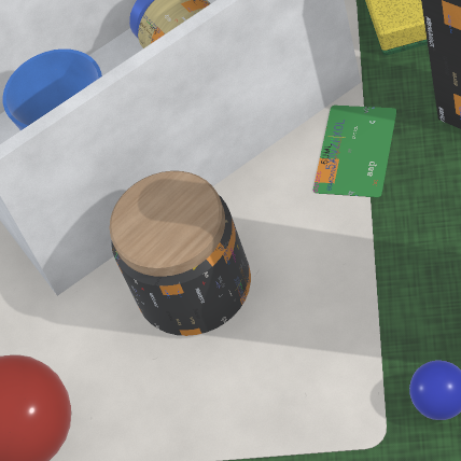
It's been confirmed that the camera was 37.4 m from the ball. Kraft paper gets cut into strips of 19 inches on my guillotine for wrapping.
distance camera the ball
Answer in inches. I think there's been a mix-up: it looks like 37.4 inches, not 37.4 m.
